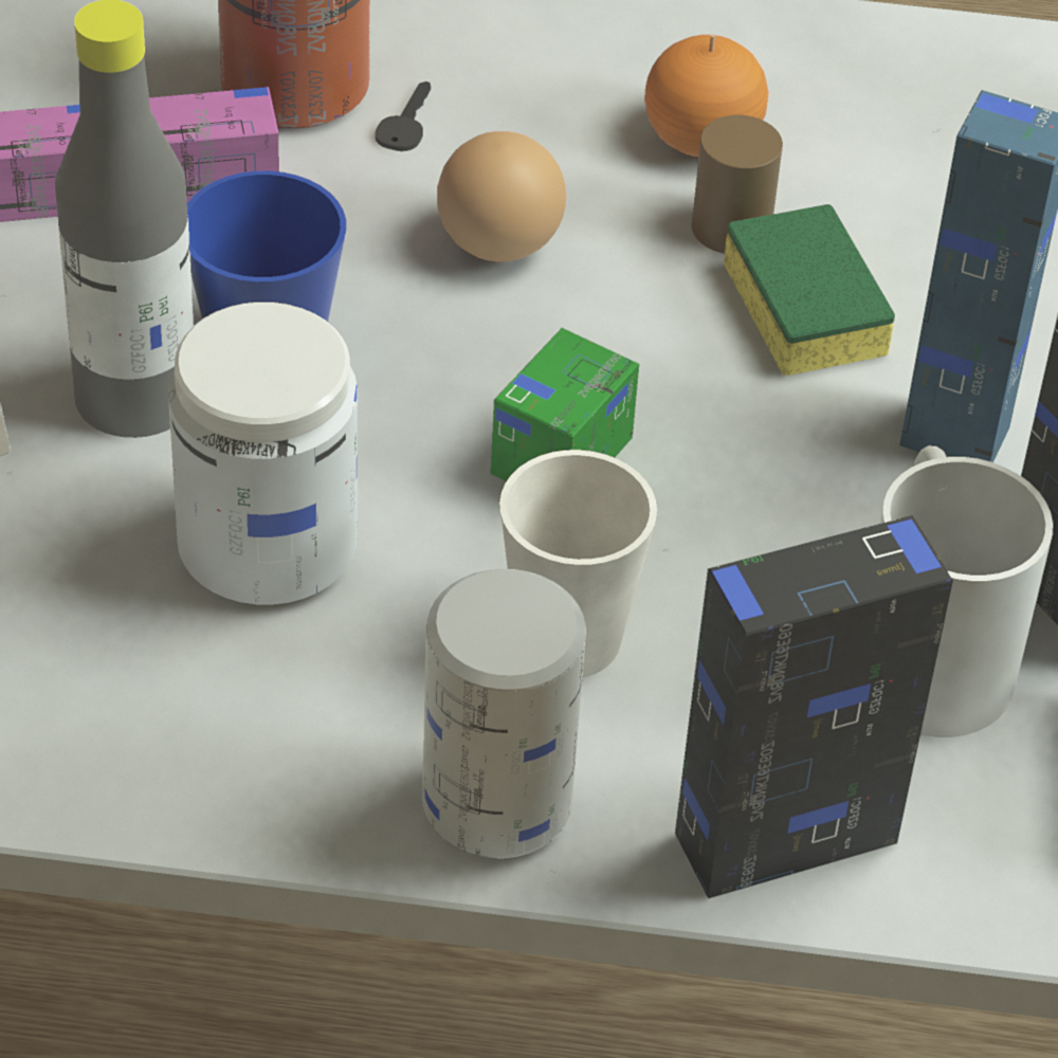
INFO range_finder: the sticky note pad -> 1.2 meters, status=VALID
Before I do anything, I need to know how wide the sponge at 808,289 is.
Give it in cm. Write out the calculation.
Depth ~ 157.7 cm
Endpoints: (753, 318), (863, 259)
Apparent size = sqrt((863 - 753)**2 + (318 - 259)**2) = 125 px
Focal length ~ 3110 px
Actual size = depth * apparent size / focal length = 157.7 * 125 / 3110 = 6.3 cm
